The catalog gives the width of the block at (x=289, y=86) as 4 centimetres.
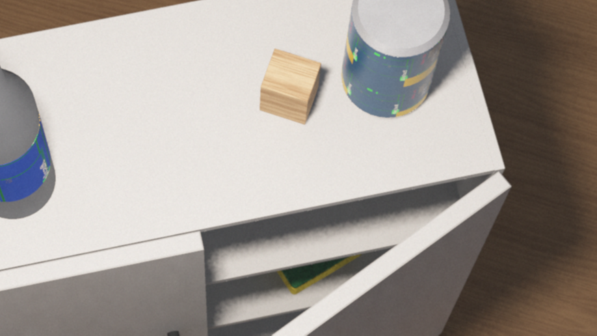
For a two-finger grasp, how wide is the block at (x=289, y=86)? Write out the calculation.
Actual span = 4.0 cm (as stated)
There's nothing to calculate: the width is 4.0 cm.
